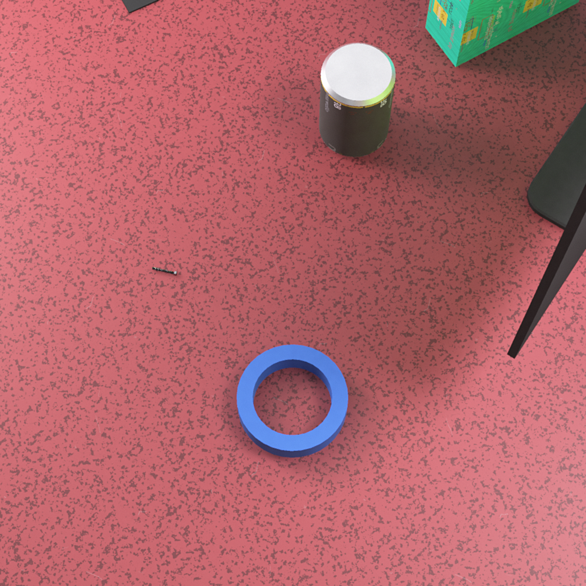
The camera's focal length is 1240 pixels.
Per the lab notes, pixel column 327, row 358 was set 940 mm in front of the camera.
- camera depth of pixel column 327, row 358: 940 mm.
